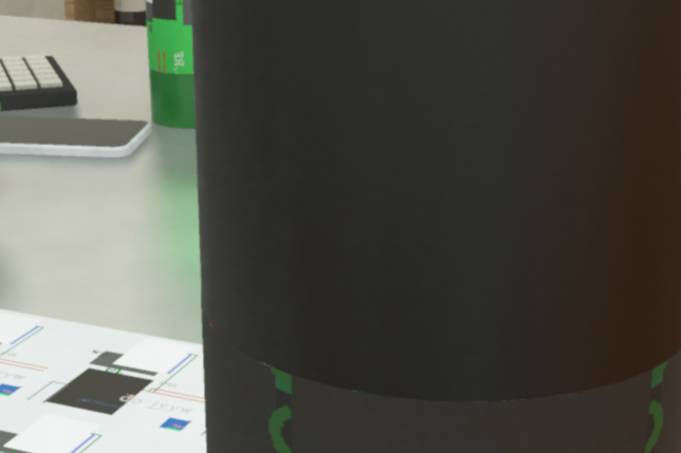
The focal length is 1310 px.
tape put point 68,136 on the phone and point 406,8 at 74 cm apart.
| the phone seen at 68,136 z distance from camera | 88.9 cm |
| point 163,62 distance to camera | 93.1 cm |
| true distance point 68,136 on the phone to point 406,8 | 74 cm |
